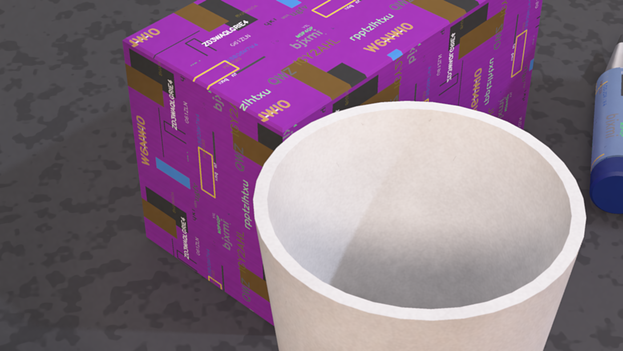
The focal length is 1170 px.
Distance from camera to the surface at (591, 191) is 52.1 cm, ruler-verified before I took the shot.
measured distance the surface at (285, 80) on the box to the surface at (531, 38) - 14.3 cm.
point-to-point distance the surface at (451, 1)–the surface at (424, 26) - 2.3 cm.
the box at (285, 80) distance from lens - 42.5 cm.
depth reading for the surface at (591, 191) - 52.1 cm.
